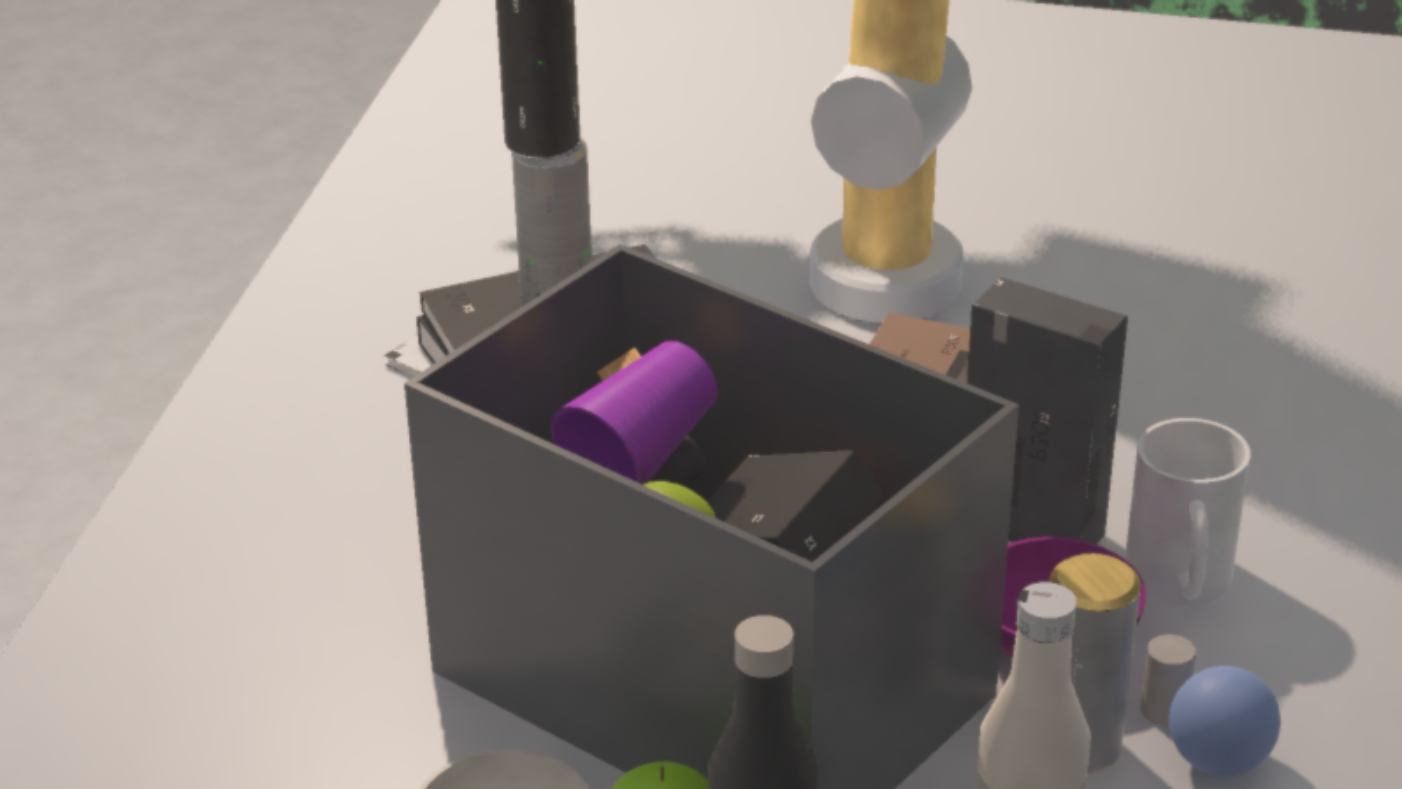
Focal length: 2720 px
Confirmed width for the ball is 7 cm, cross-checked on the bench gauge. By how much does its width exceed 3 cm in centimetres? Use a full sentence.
Going by the figure you gave, it's 4 cm.
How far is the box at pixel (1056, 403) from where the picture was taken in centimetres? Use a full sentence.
The box at pixel (1056, 403) has a depth from the camera of 189 cm.
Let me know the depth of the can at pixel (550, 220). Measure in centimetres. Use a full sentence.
The camera sees the can at pixel (550, 220) at a depth of 205 cm.
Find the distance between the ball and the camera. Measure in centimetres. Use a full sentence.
The z-distance from the camera to the ball is 174 cm.
